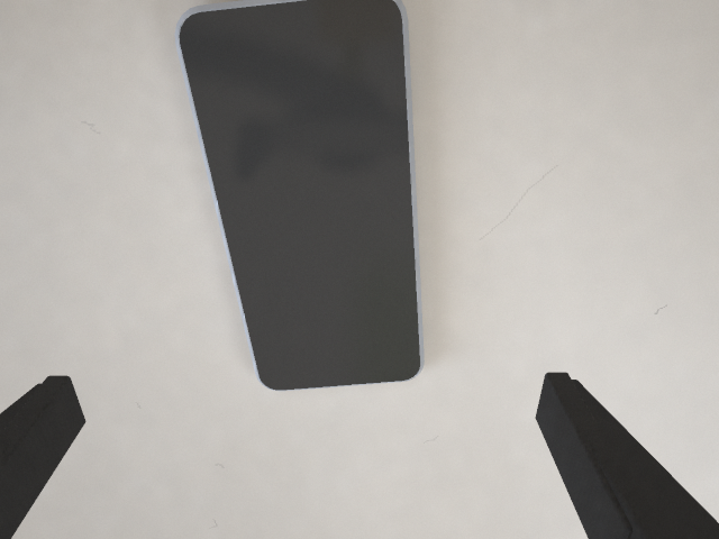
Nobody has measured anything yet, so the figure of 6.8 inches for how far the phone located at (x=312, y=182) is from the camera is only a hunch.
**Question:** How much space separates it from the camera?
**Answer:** 7.1 inches

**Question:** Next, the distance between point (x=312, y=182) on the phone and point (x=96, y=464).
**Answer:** 7.7 inches

